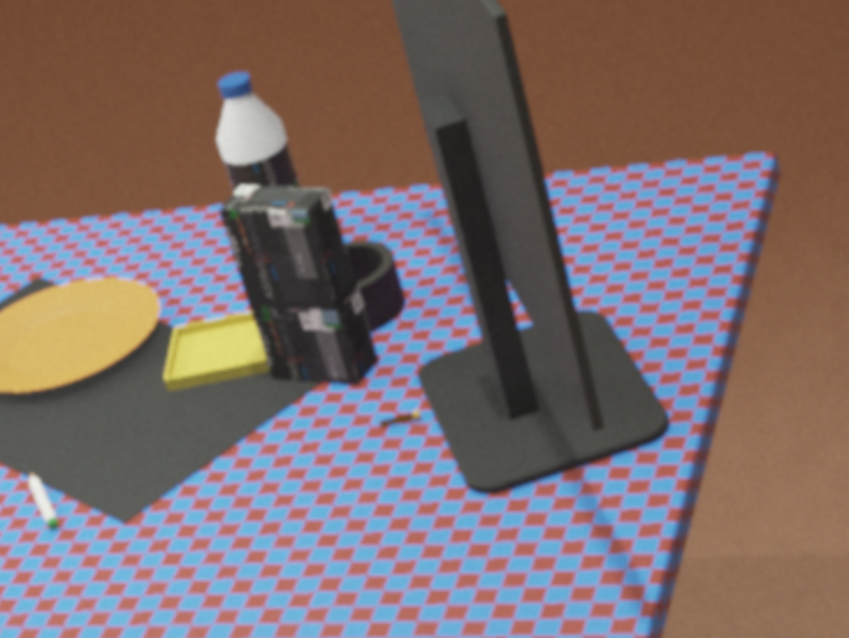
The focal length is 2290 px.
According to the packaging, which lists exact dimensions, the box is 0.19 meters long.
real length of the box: 0.19 meters
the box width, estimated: 0.1 meters
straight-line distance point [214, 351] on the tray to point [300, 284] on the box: 0.19 meters
